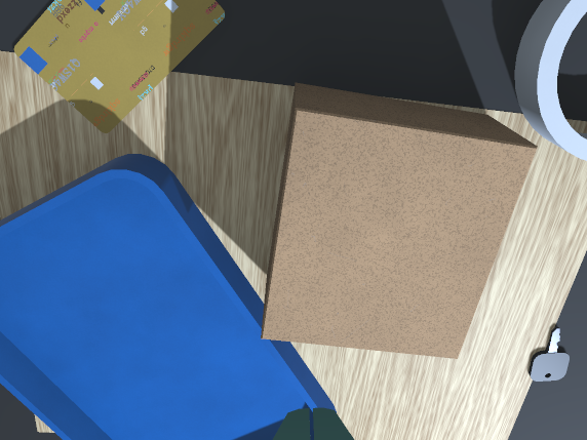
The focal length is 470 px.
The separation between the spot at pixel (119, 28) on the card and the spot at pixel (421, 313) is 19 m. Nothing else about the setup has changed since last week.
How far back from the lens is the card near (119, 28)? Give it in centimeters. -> Its depth is about 21.9 centimetres.
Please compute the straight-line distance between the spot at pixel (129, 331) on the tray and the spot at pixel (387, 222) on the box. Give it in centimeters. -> Looks like 18 centimetres.
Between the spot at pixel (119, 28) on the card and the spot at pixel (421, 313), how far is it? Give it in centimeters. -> It looks closer to 19.2 centimetres, so I'd double-check that 19 m.
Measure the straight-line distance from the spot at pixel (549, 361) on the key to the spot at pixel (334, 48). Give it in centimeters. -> Around 24.4 centimetres, point to point.
